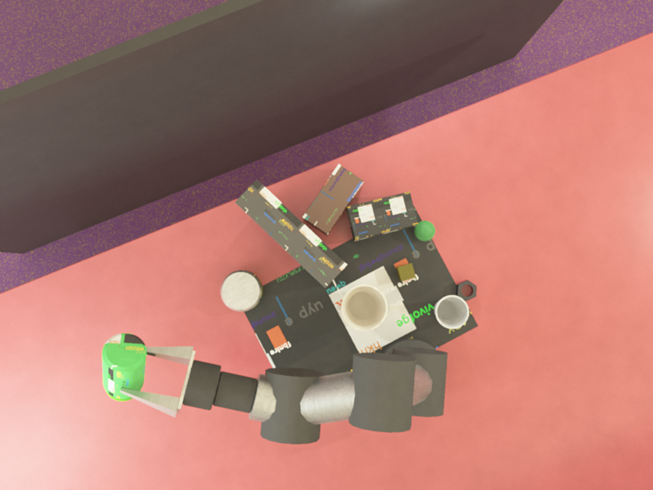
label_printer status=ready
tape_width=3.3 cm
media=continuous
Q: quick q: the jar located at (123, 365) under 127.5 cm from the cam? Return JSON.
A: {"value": true}
